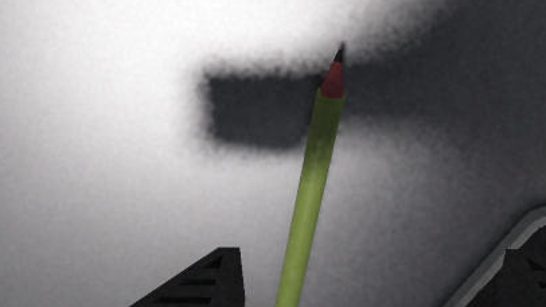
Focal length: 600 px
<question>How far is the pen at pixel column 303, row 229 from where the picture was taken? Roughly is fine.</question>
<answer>19cm</answer>
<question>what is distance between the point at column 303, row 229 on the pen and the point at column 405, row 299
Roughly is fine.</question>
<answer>5cm</answer>
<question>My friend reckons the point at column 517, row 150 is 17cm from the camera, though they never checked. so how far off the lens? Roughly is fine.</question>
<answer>18cm</answer>
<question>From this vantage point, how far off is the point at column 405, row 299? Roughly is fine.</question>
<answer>21cm</answer>
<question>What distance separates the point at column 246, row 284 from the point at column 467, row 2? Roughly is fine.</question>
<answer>12cm</answer>
